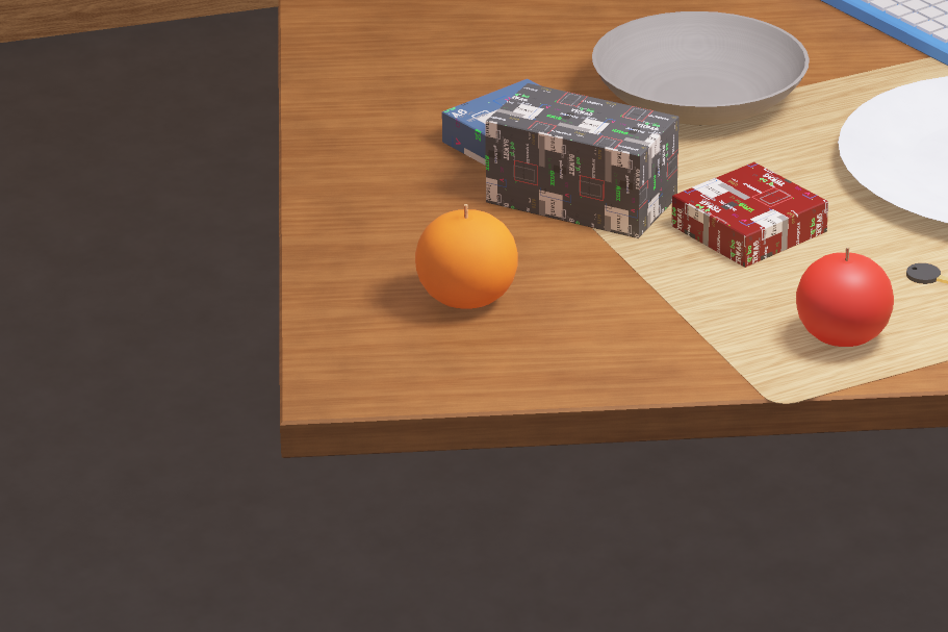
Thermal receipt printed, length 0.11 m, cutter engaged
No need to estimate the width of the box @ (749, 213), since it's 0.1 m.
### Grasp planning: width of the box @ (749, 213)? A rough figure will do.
0.1 m

